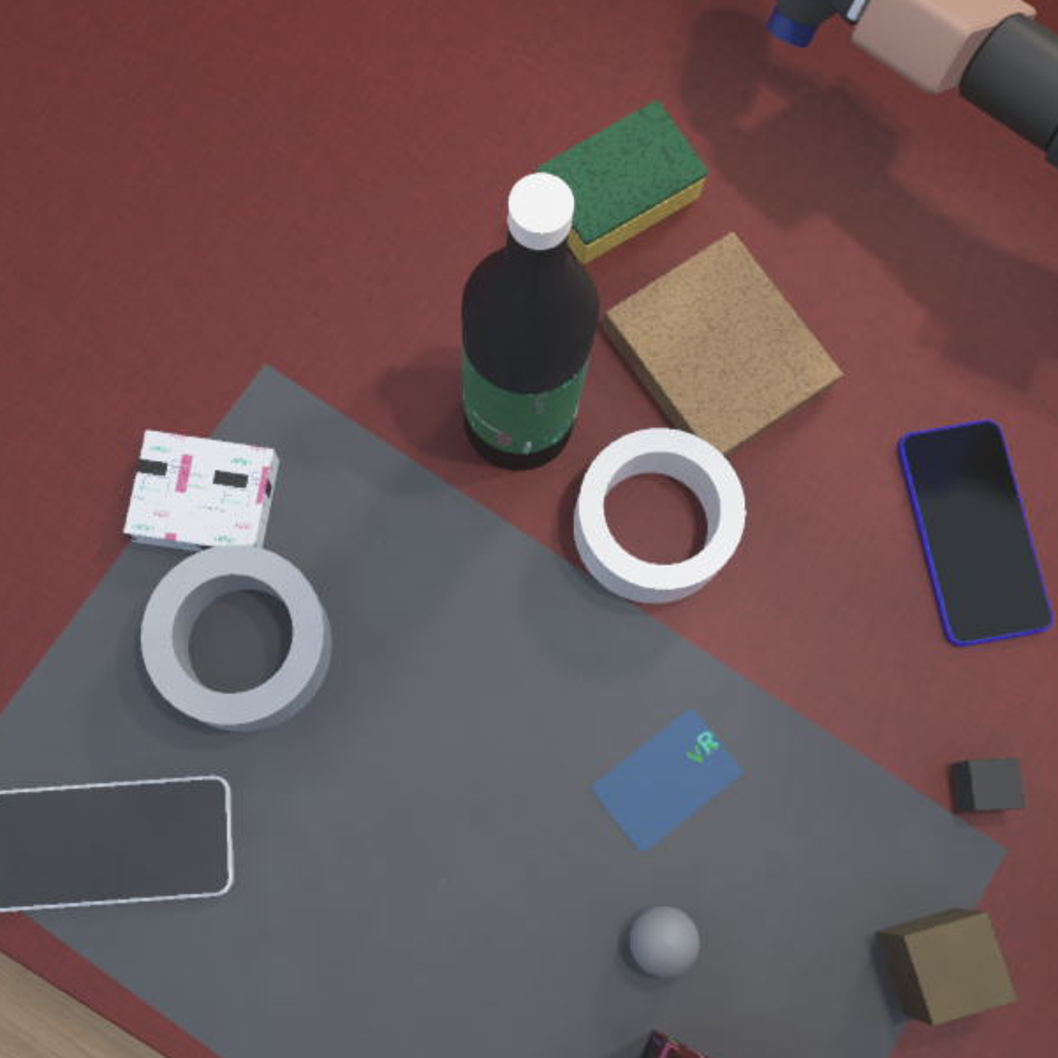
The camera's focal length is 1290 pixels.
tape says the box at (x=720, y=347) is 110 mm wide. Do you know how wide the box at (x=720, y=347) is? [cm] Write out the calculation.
True size = 11.0 cm (as stated)
No estimate is needed, so the answer is 11.0 cm.
